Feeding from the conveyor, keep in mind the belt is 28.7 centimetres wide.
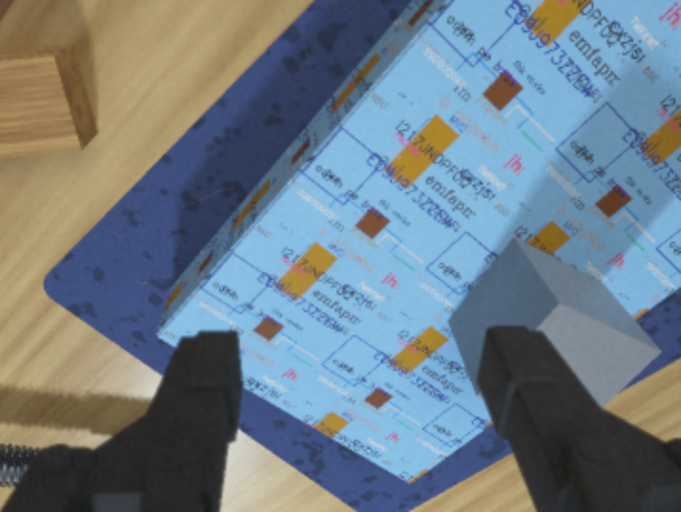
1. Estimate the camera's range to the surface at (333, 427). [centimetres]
Approx. 23.9 centimetres
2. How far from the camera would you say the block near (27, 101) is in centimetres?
Approx. 17.9 centimetres
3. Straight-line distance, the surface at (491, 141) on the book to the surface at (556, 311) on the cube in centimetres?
Approx. 5.5 centimetres
